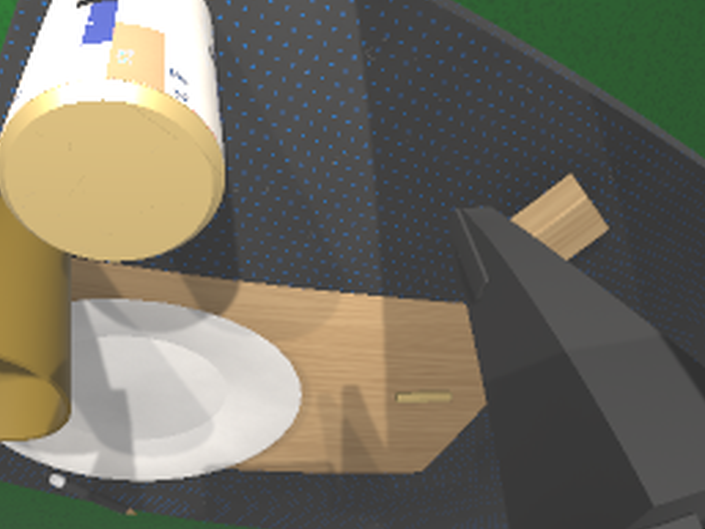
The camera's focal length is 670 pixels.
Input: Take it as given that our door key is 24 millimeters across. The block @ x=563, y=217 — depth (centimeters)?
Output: It's 38.5 cm away.
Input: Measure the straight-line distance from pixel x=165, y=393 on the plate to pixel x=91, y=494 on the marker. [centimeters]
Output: I'd say 19.6 cm.
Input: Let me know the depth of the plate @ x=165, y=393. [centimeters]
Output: About 46.8 cm.
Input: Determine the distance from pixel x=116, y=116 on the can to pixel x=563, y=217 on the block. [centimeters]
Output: About 28.3 cm.
